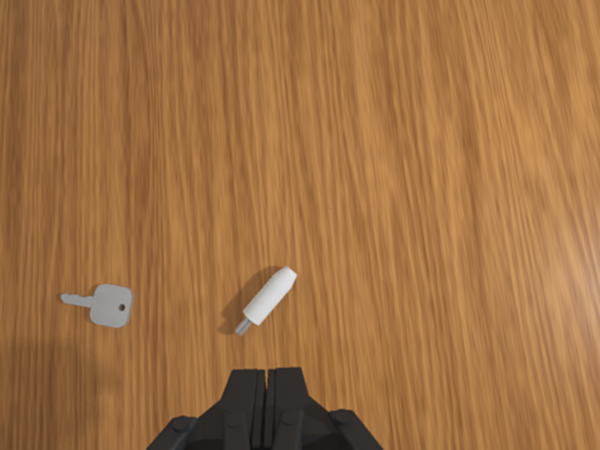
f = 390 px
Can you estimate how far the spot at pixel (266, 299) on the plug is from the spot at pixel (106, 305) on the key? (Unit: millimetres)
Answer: 94 millimetres.
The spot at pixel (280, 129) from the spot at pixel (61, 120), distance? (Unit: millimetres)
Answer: 140 millimetres.
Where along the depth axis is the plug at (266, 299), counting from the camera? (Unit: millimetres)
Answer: 202 millimetres.
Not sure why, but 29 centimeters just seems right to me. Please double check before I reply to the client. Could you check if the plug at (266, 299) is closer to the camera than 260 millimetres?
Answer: Yes.
